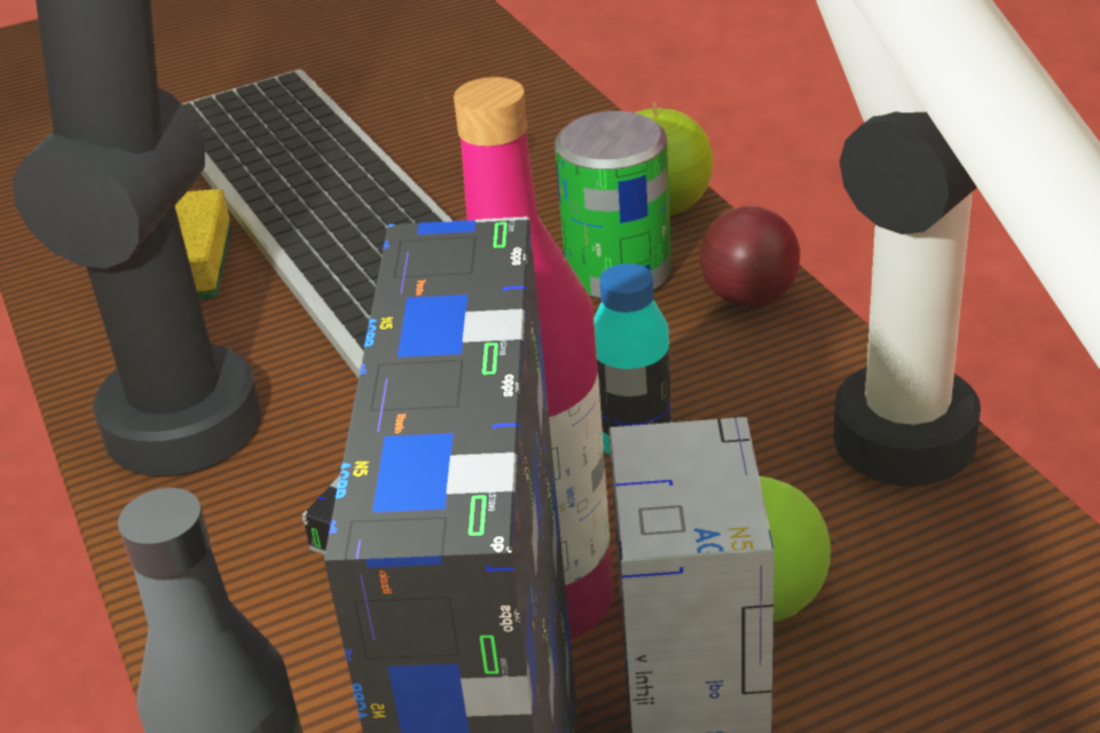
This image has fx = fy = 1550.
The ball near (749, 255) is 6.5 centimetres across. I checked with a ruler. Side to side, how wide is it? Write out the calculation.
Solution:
Actual size = 6.5 cm, as given
So the width is 6.5 cm.
